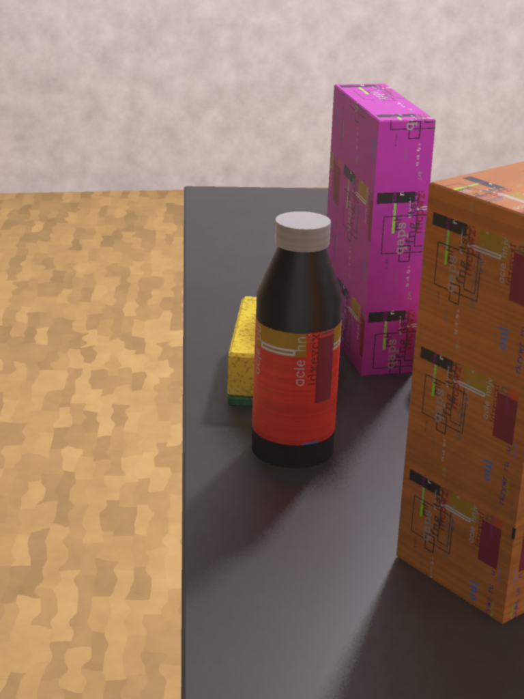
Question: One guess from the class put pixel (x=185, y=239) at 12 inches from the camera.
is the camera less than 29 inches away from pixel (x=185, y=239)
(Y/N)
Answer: N.

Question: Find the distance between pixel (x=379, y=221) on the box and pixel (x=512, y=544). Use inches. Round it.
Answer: 11 inches.

